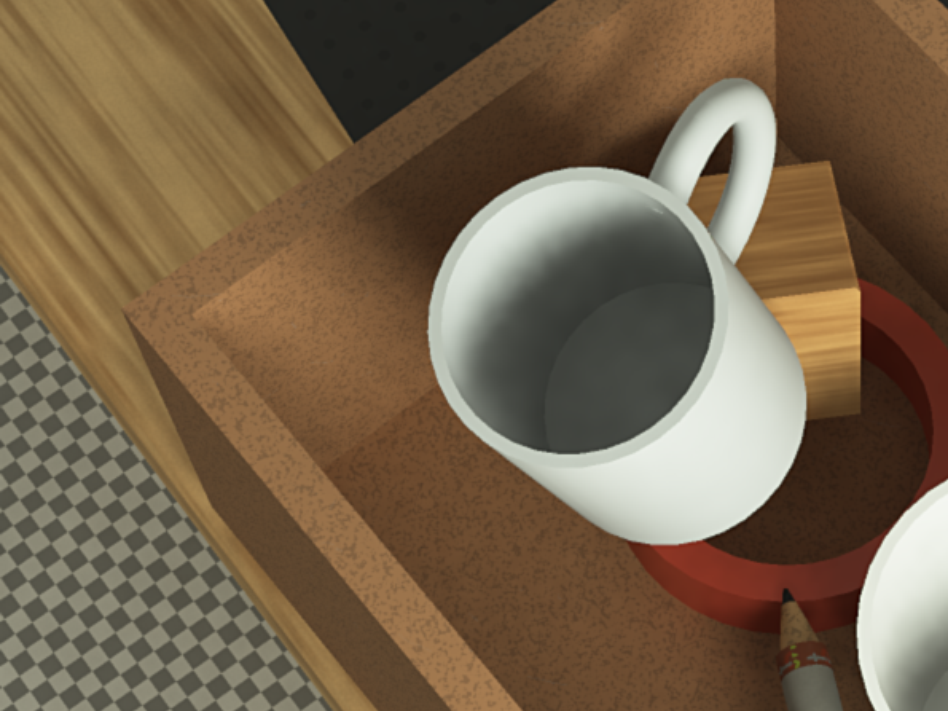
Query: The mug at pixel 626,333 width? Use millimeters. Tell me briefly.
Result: I'd put it at 78 mm.
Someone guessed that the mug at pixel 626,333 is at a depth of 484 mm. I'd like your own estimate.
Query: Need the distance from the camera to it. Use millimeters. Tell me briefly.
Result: Somewhere near 743 mm.
